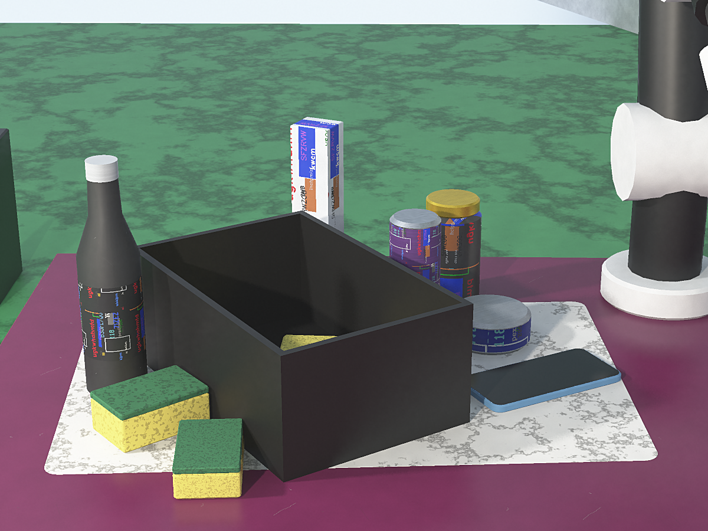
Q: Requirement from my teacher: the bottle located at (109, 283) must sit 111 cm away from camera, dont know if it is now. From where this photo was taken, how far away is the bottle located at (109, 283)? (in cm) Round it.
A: 131 cm
